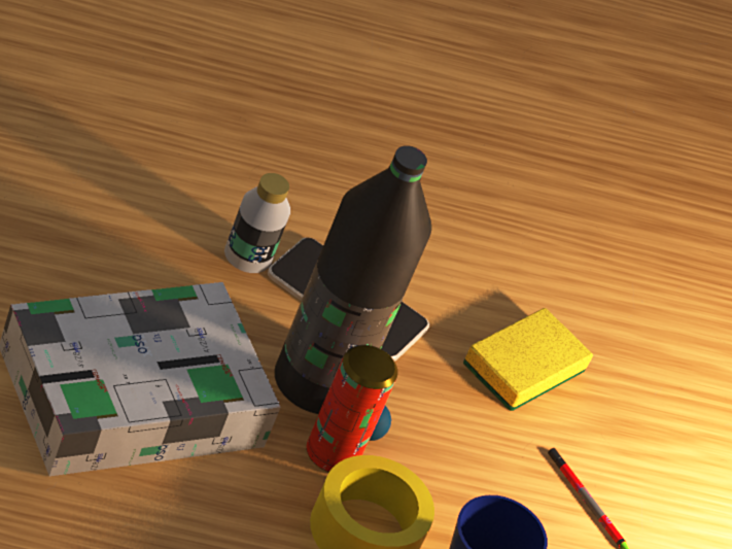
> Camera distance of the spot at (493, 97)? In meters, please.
3.05 metres
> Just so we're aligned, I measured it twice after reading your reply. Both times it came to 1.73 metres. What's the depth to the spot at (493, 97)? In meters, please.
1.73 metres
